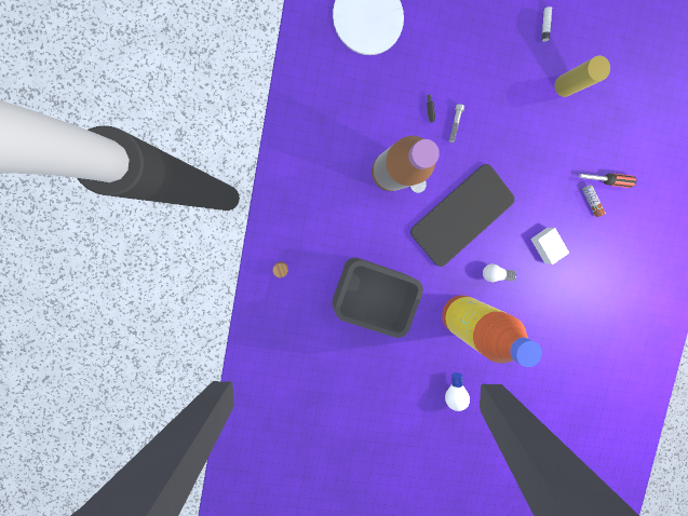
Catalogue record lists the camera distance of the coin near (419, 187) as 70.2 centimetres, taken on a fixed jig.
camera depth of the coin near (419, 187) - 70.2 centimetres
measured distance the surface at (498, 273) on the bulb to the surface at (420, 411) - 31 centimetres
